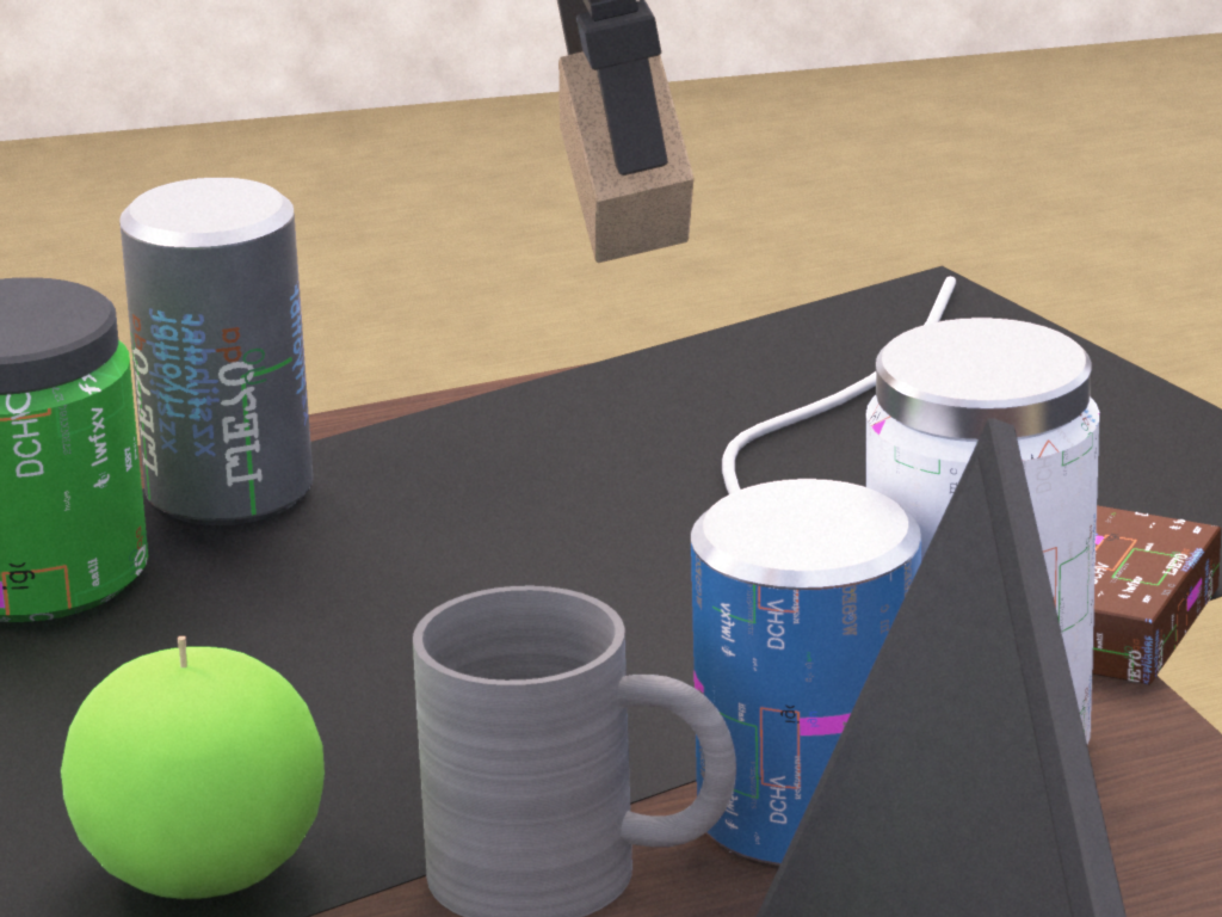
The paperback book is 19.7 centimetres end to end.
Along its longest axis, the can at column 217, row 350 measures 13.4 centimetres.
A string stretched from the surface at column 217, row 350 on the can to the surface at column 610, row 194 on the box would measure 25 centimetres.
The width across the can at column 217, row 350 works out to 6.4 centimetres.
